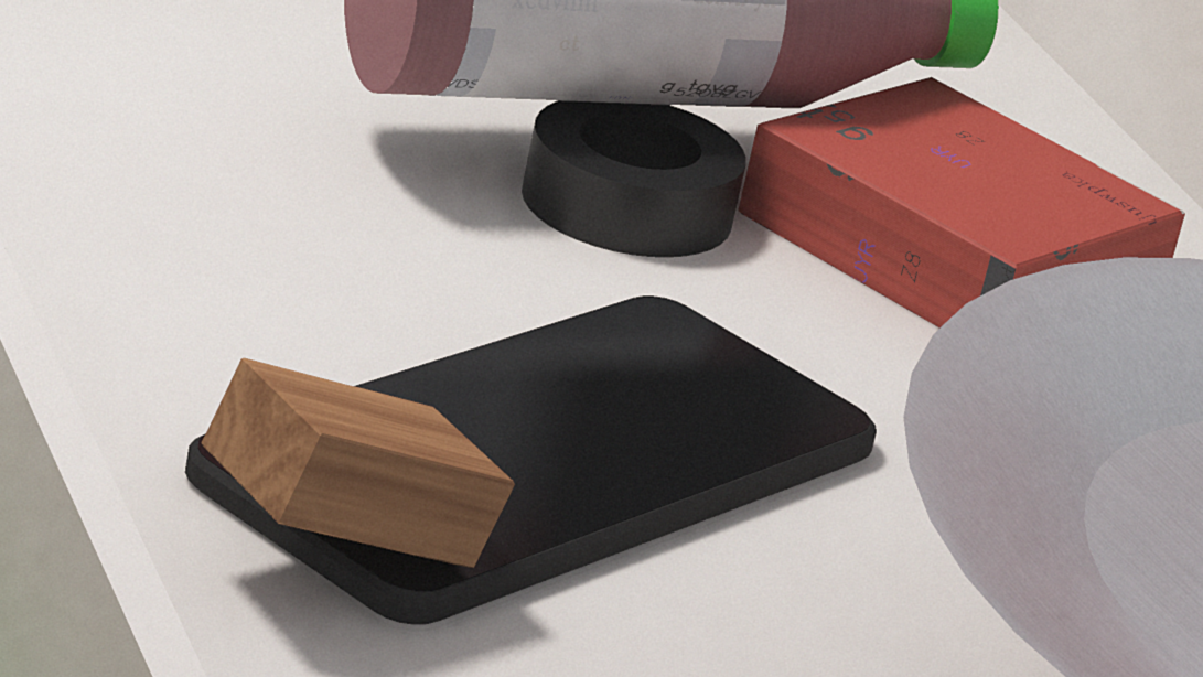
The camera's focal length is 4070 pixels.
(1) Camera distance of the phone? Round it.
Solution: About 36 inches
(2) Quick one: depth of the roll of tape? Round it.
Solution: About 40 inches
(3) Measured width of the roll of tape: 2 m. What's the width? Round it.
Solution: About 2 inches, going by the photo. Is 2 m a typo?
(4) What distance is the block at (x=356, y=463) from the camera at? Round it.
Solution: About 33 inches
